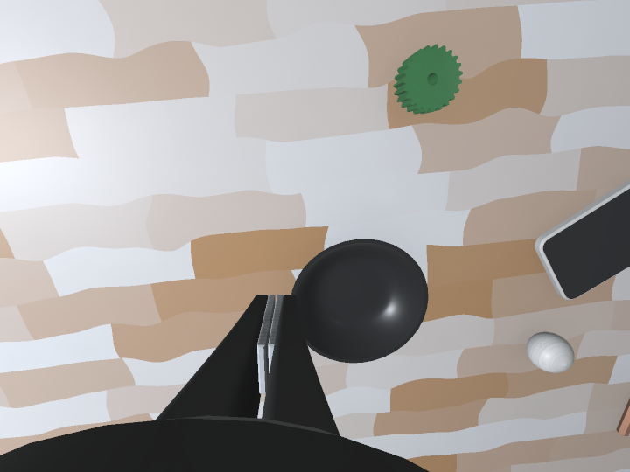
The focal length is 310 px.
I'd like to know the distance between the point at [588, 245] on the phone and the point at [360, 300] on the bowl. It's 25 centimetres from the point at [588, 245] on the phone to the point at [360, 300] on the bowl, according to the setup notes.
25 centimetres
